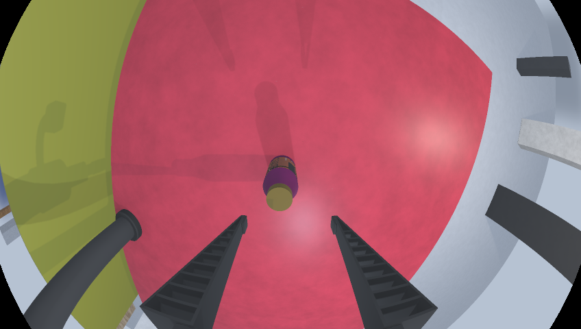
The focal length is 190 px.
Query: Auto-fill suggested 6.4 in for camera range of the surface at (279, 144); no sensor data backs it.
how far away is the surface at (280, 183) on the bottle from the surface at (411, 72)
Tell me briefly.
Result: Roughly 12.7 in in a straight line.
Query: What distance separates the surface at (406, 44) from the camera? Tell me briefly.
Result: Roughly 10.7 in.
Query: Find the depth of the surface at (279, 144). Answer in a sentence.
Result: It's roughly 12.7 in from the lens.
